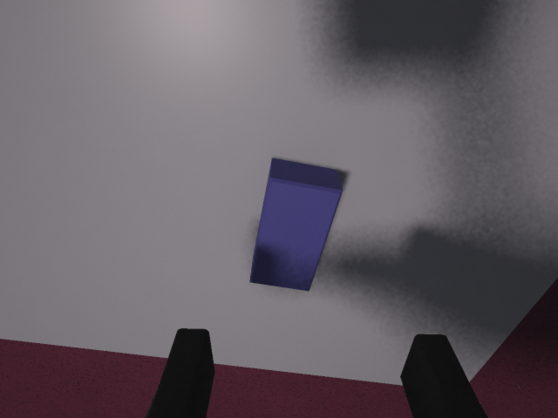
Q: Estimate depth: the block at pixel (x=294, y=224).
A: 134 mm
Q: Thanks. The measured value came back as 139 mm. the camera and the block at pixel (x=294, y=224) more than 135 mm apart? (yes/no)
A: yes
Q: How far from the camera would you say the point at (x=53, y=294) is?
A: 196 mm
